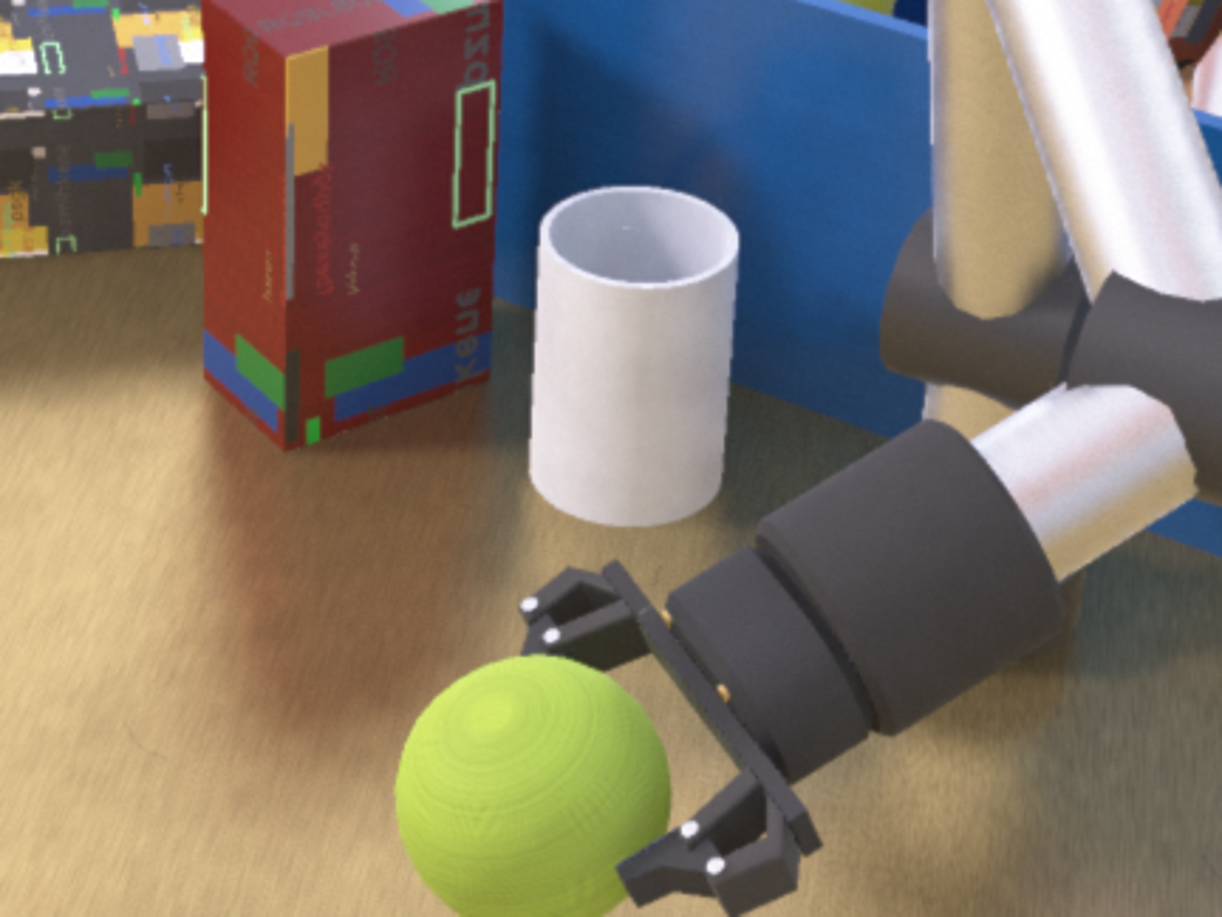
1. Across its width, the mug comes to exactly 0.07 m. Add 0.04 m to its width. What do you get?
It works out to 0.11 m.
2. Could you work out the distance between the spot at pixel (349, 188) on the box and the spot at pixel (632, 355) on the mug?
0.12 m
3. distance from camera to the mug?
Depth: 1.3 m.
